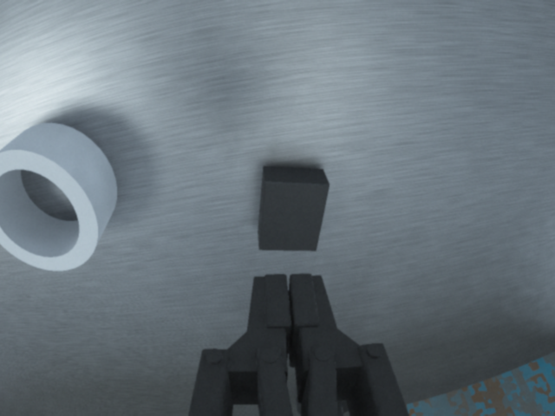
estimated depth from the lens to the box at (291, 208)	252 mm.
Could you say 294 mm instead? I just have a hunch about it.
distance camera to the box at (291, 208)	252 mm.
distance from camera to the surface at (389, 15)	204 mm.
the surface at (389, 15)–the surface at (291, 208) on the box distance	151 mm.
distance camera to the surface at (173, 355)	385 mm.
